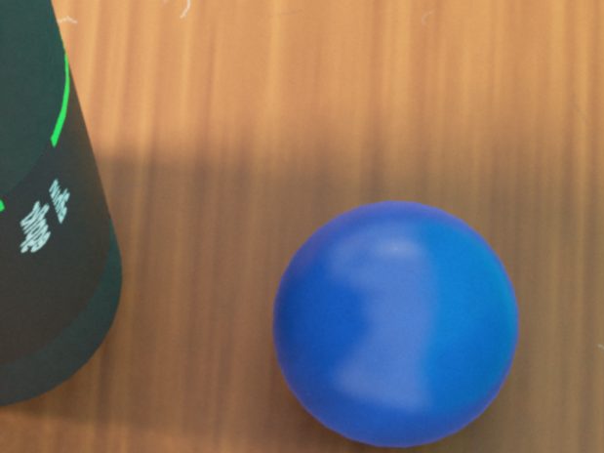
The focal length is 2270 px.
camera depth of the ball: 22.9 in
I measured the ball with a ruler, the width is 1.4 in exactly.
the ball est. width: 1.4 in
